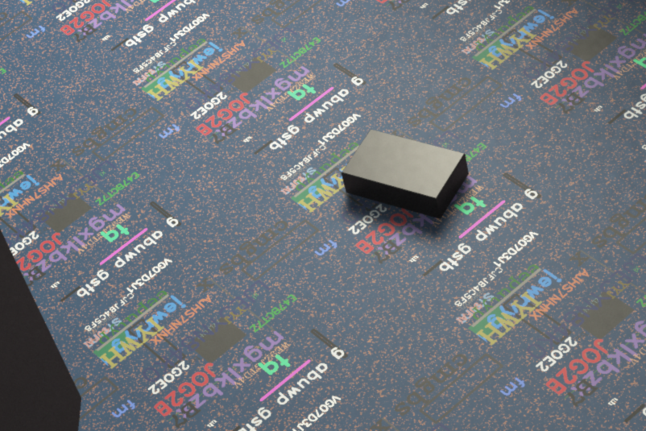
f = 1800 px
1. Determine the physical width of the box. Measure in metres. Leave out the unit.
0.06
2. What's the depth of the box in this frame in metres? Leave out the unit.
1.59
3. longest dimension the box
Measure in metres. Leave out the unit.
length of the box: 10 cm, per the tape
0.1
